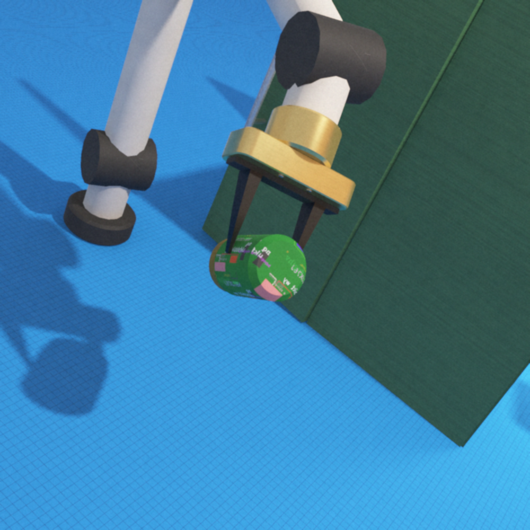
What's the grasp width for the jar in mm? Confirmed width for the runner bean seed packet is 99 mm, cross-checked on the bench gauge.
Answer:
59 mm
